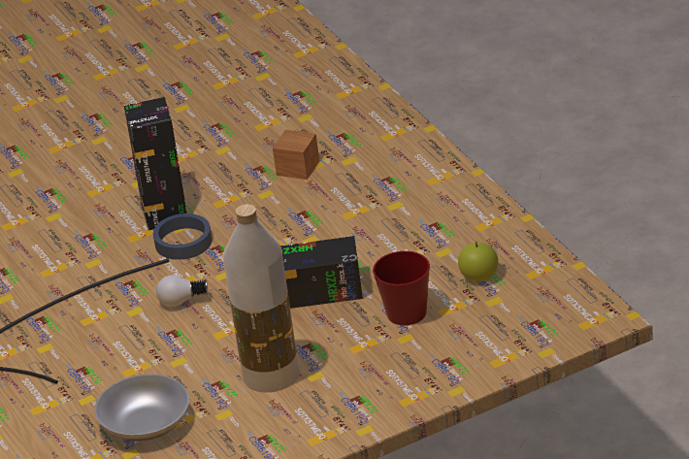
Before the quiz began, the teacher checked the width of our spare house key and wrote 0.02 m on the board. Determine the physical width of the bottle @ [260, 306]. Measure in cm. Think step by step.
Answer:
Distance: about 495.4 cm
Edge pixels: (230, 302), (287, 293)
Size in pixels = sqrt((287 - 230)^2 + (302 - 293)^2) = 58 px
Focal length: about 3320 px
Real size = distance * size in pixels / focal length = 495.4 * 58 / 3320 = 8.7 cm
